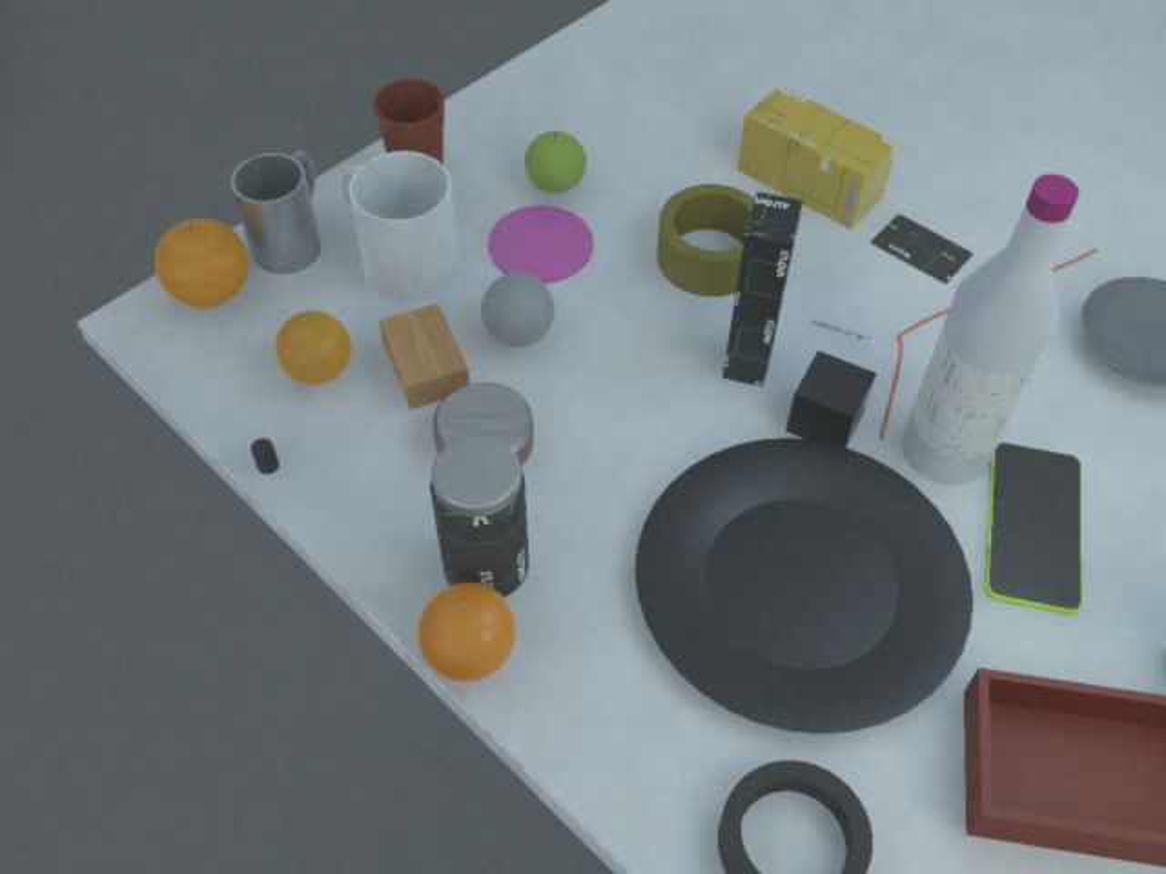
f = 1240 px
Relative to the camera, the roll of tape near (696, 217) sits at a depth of 120.6 cm.
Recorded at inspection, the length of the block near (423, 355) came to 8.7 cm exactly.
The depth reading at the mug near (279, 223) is 112.8 cm.
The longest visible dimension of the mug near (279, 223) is 11.1 cm.
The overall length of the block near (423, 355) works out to 8.7 cm.
